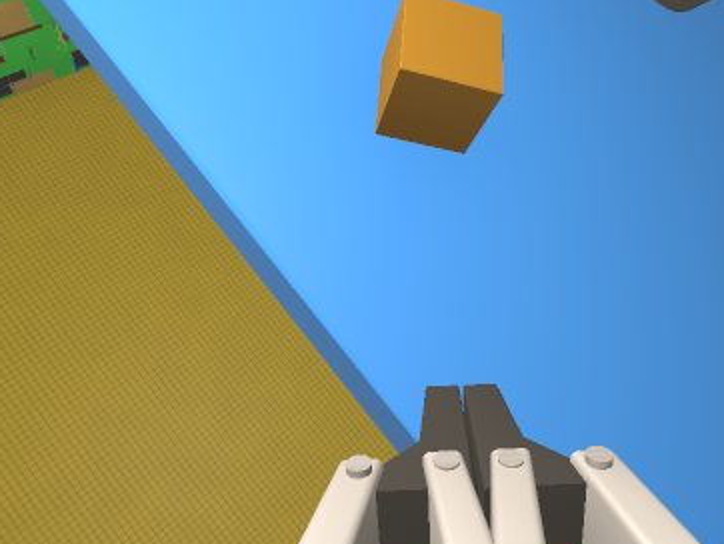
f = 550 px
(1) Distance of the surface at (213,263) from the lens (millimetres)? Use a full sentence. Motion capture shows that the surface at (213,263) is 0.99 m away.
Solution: The surface at (213,263) has a depth from the camera of 990 mm.
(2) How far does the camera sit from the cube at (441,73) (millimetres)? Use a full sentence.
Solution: The camera is separated from the cube at (441,73) by 172 mm.
